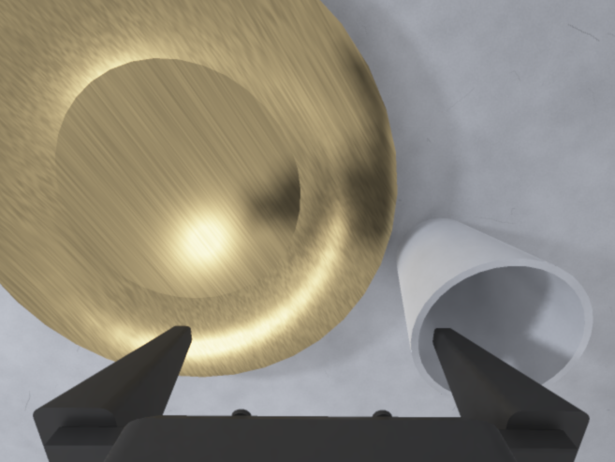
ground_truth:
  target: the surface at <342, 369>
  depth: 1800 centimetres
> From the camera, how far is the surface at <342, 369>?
Roughly 23.3 centimetres. The 1800 centimetres figure must have the wrong number or unit.
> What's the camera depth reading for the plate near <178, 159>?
17.9 centimetres
